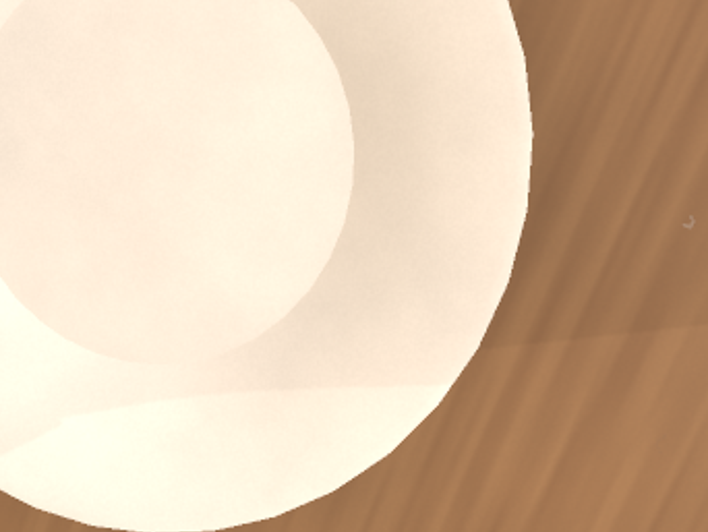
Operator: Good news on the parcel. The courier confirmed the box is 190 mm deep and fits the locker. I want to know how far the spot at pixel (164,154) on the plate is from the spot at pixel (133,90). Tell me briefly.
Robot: Looks like 17 mm.
